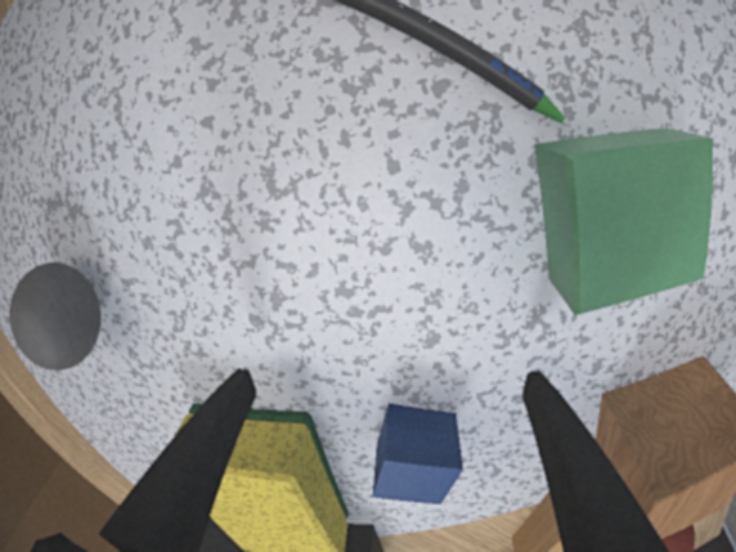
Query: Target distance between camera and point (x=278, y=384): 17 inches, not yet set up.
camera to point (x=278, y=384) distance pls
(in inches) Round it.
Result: Approximately 5 inches.
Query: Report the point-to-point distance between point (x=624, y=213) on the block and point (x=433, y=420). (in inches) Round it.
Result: Approximately 4 inches.
